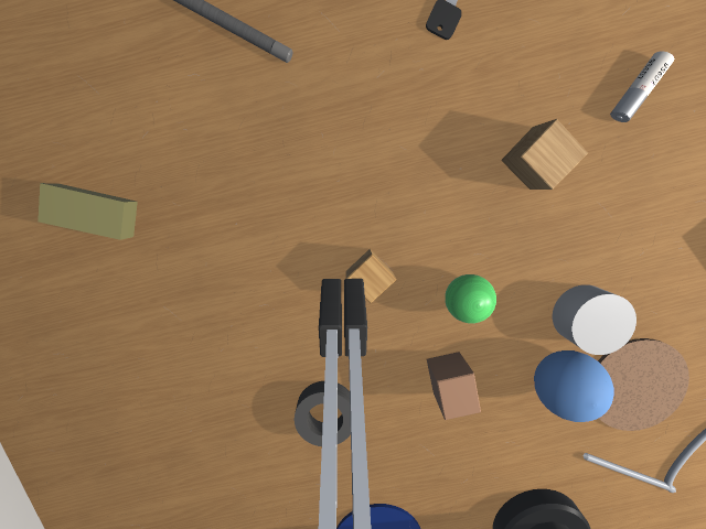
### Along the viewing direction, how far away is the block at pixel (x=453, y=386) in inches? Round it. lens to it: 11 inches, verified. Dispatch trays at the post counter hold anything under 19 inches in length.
11 inches.

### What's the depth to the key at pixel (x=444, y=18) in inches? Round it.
10 inches.

